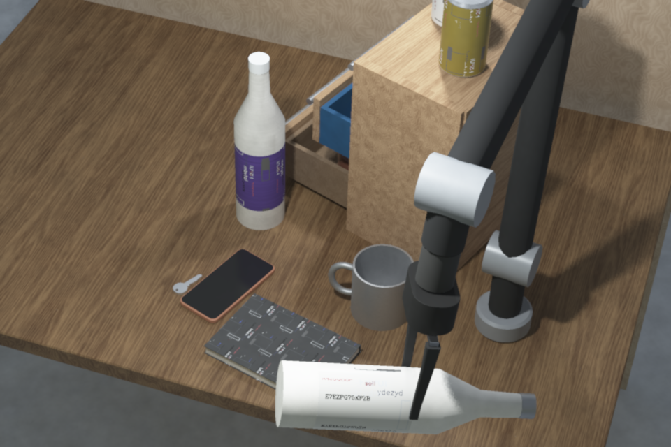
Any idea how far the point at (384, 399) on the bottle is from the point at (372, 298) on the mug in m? 0.42
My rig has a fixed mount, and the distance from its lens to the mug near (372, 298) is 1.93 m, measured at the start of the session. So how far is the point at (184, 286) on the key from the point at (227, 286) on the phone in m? 0.06
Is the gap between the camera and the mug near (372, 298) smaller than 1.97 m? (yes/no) Yes.
